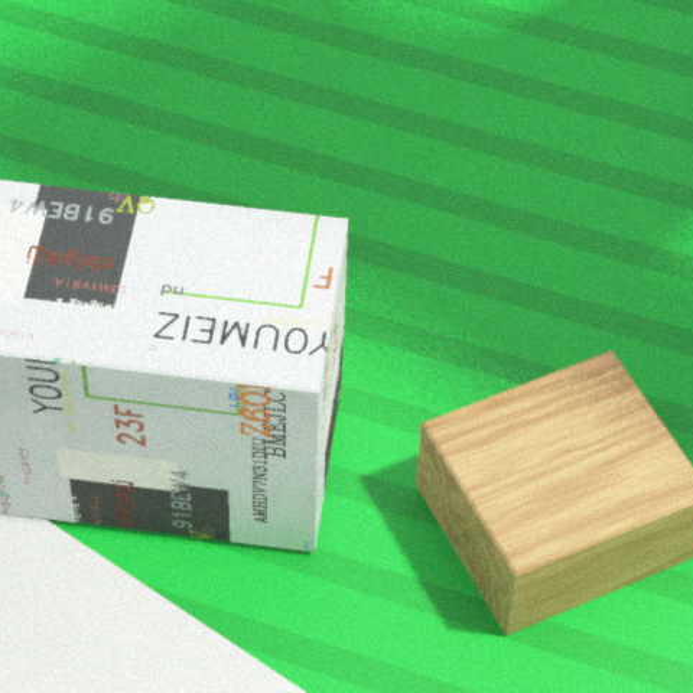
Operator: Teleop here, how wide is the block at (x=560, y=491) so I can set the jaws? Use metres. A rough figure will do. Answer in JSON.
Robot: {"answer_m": 0.07}
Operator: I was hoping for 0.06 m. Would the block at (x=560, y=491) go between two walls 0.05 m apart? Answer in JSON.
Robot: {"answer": false}
